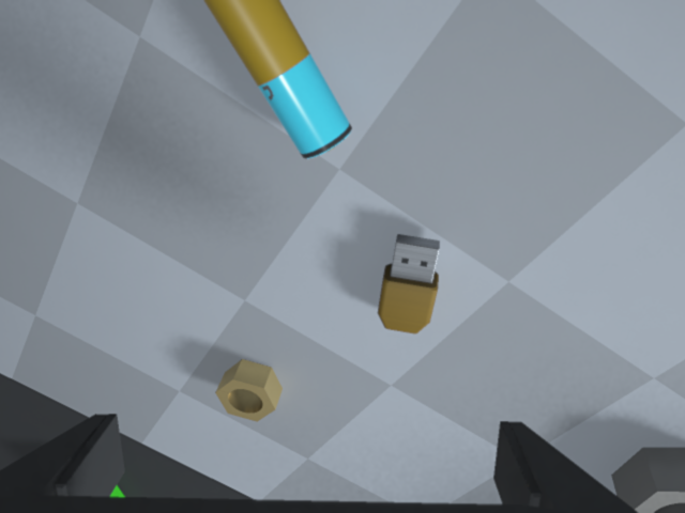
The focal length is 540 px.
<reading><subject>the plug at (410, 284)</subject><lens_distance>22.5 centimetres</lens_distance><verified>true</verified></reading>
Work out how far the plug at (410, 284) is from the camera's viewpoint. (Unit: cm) 22.5 centimetres
